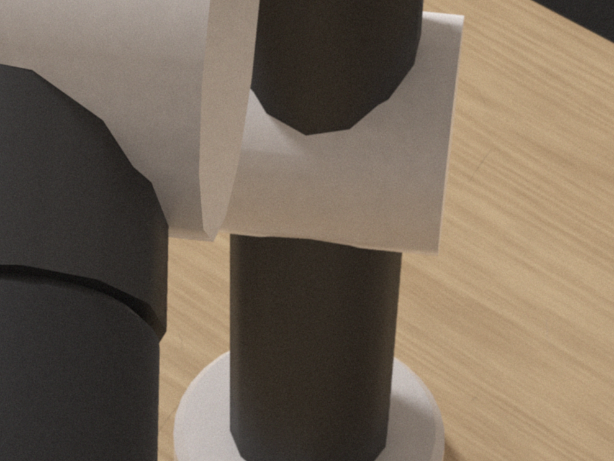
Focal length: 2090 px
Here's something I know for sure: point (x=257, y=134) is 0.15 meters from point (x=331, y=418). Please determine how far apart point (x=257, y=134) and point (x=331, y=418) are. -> Straight line: 0.15 meters.
